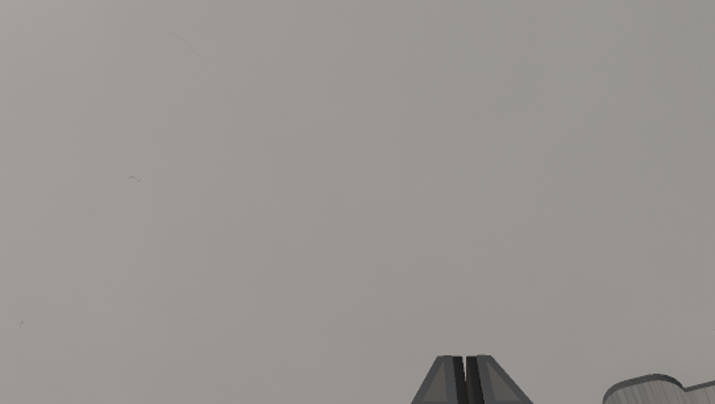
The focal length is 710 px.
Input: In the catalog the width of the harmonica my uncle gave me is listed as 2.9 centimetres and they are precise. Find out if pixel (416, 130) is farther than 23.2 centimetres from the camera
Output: nope
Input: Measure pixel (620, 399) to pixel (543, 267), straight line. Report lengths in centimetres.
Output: 4.1
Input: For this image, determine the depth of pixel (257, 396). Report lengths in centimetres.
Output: 20.3
